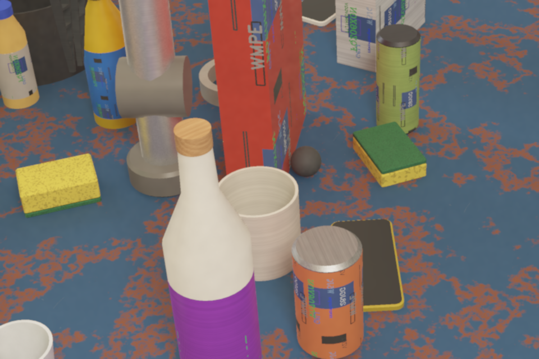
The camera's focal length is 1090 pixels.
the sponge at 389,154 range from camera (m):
1.29
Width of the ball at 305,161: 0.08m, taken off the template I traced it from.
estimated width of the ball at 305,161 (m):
0.08
